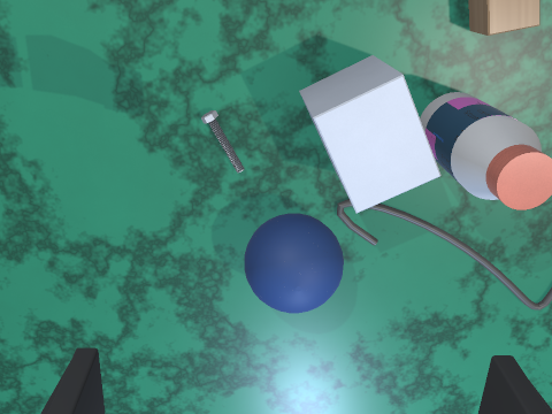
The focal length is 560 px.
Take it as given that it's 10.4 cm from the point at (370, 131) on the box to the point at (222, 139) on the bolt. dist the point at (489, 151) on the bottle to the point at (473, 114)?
Around 3.6 cm.

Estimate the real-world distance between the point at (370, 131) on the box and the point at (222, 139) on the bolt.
10.4 cm.

